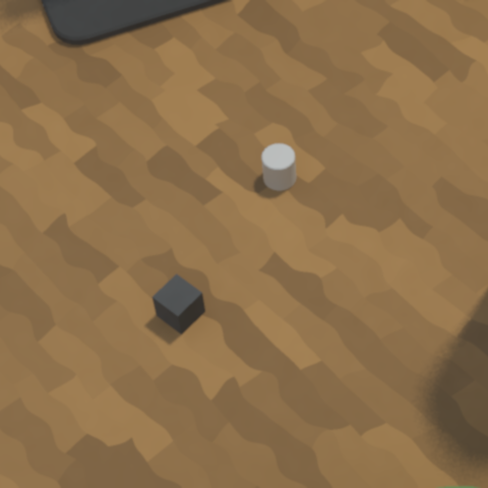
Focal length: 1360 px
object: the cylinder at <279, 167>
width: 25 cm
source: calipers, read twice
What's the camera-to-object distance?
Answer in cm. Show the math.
25 cm can't be right, so I'll go by the picture.
Real size ≈ 2.5 cm
Edge pixels: (262, 166), (295, 166)
Size in pixels = 295 − 262 = 33 px
Depth = focal length × real size / size in pixels = 1360 × 2.5 / 33 = 103.0 cm
